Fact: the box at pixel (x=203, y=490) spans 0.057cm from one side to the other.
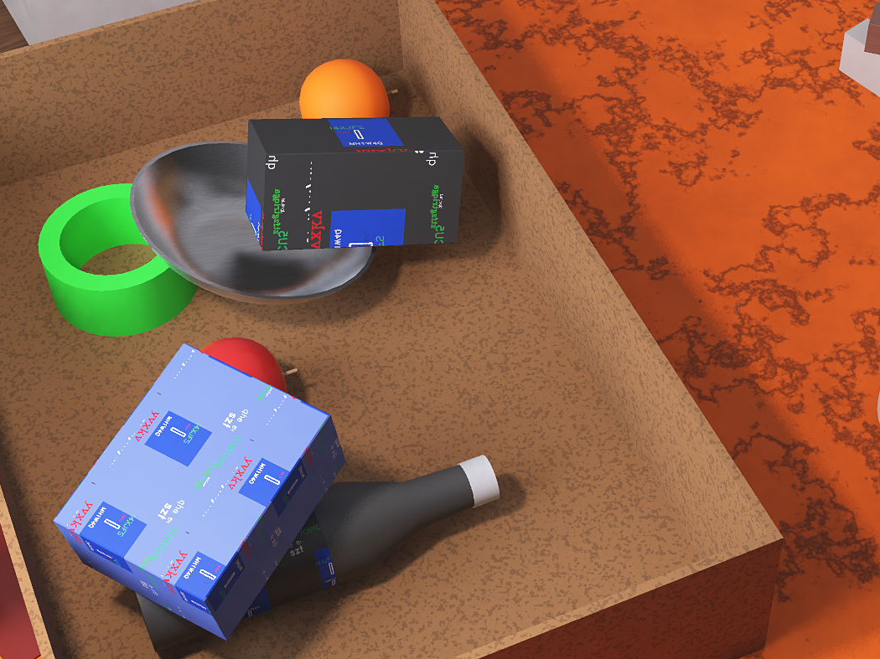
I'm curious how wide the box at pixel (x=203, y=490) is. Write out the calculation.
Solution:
0.057cm can't be right, so I'll go by the picture.
Distance from the camera ≈ 104.4 cm
Opposite edges: (119, 431), (290, 544)
Size in pixels = √((290 - 119)² + (544 - 431)²) = 205 px
Focal length ≈ 1790 px
Real size = distance from the camera · size in pixels / focal length = 104.4 · 205 / 1790 = 12.0 cm
